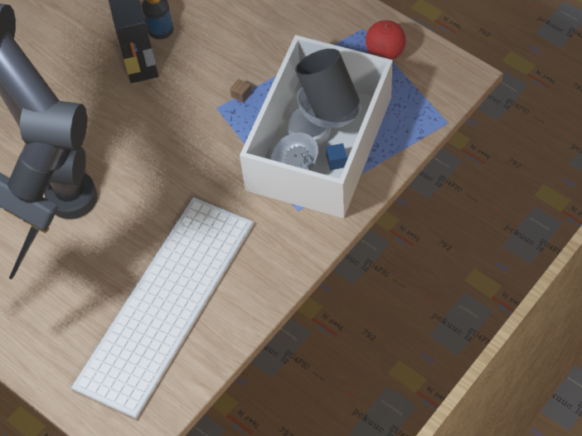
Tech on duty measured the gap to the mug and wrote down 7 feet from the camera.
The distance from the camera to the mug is 7 feet.
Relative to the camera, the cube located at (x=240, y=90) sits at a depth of 8 feet.
